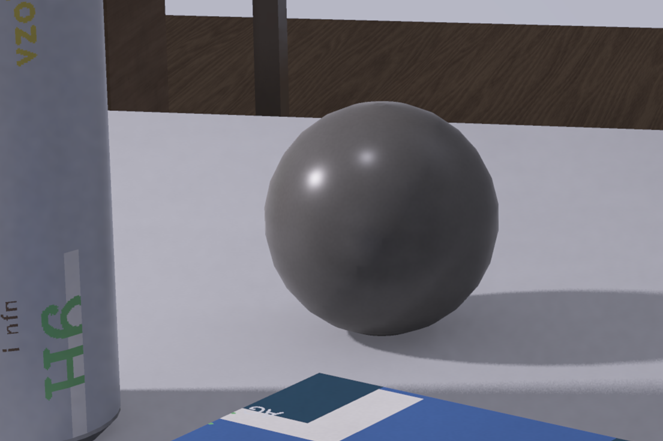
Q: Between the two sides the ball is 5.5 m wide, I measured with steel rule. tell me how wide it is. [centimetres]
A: About 5.5 centimetres, going by the photo. Is 5.5 m a typo?
